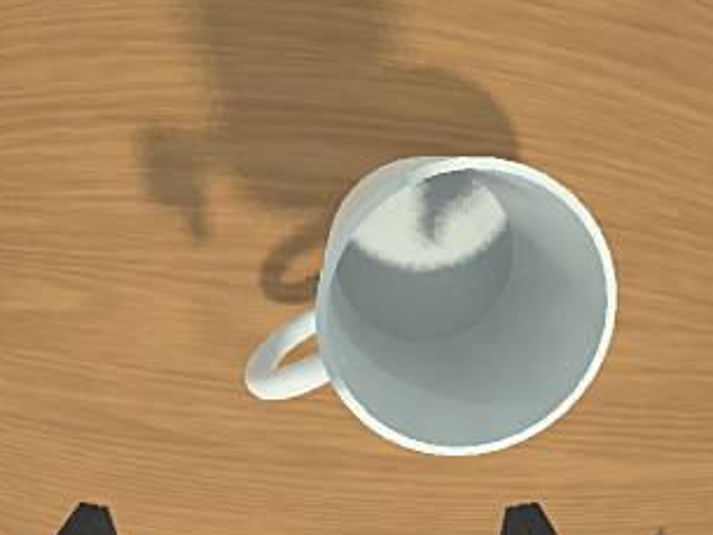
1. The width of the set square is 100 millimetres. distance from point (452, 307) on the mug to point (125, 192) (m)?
0.162 meters
